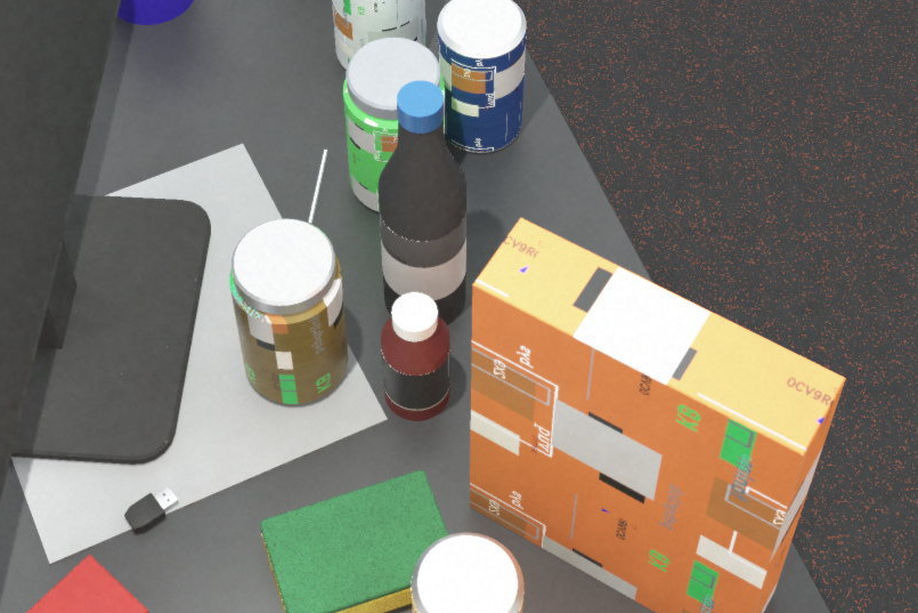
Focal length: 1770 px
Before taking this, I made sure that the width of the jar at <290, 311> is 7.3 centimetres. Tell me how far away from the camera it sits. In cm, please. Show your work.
Physical size ≈ 7.3 cm, as given
Edge pixels: (235, 316), (344, 306)
Size in the image = √((344 − 235)² + (316 − 306)²) = 109 px
Depth = focal length × physical size / size in the image = 1770 × 7.3 / 109 = 118.5 cm
